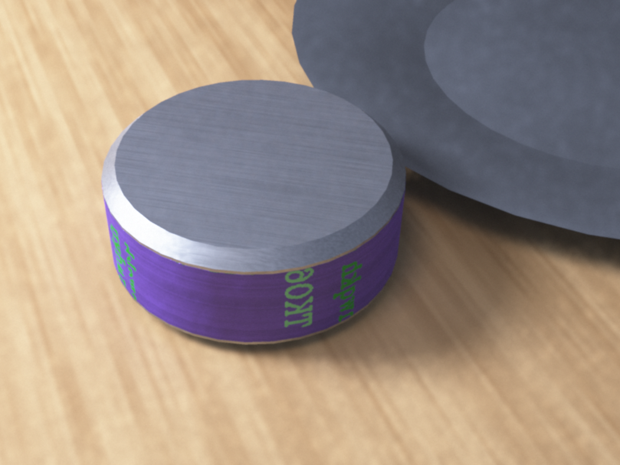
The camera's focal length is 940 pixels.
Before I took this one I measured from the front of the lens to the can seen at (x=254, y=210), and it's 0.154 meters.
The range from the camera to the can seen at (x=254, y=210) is 0.154 meters.
